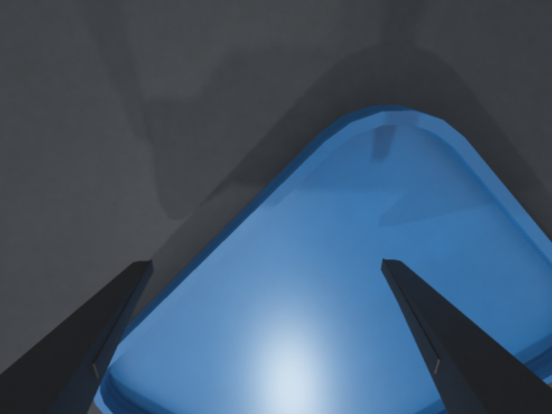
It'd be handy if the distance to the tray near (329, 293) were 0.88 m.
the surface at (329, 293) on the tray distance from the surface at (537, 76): 0.11 m
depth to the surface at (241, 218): 0.13 m
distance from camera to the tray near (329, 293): 0.15 m
